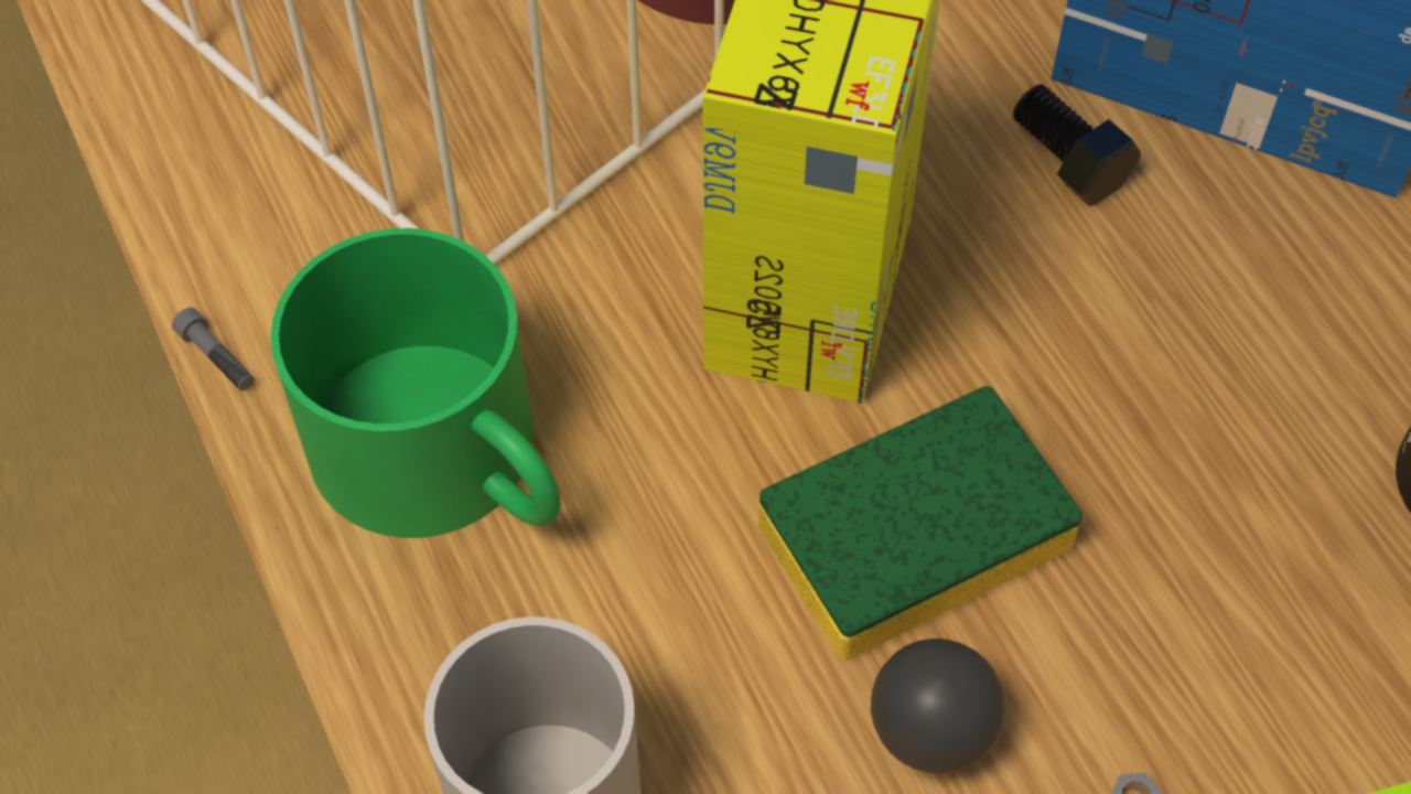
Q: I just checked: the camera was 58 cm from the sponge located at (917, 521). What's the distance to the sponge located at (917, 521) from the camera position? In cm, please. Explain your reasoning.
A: Depth = 58.0 cm, as given
So the depth is 58.0 cm.
